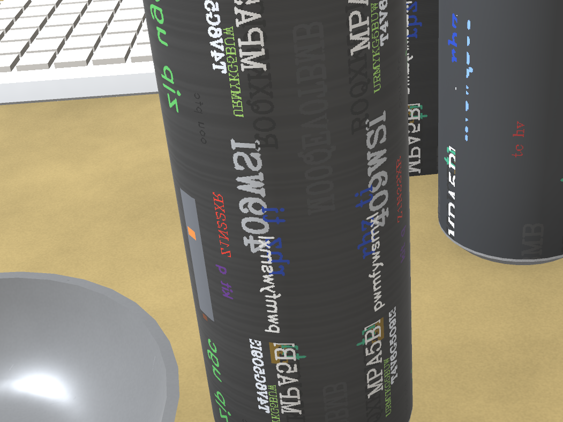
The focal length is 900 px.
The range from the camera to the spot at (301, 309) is 19.2 centimeters.
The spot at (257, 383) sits 20.6 centimeters from the camera.
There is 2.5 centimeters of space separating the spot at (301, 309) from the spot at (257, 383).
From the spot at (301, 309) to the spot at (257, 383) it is 2.5 centimeters.
